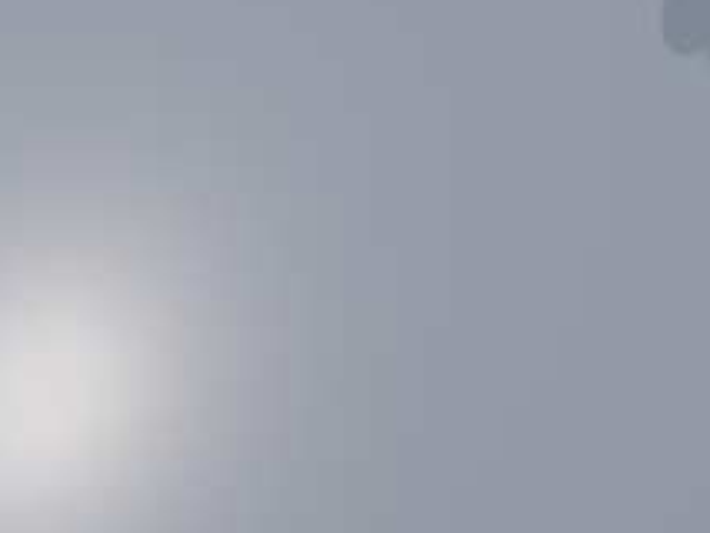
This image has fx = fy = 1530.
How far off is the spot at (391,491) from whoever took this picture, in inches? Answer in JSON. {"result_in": 8.5}
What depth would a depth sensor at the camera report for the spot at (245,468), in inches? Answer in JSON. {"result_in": 8.5}
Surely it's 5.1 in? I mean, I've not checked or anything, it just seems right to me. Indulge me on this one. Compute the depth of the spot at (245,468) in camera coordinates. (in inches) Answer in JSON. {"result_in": 8.5}
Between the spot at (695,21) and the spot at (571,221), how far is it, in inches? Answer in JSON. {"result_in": 1.2}
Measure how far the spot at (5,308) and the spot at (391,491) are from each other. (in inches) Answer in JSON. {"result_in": 2.3}
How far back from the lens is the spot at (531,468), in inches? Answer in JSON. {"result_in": 8.4}
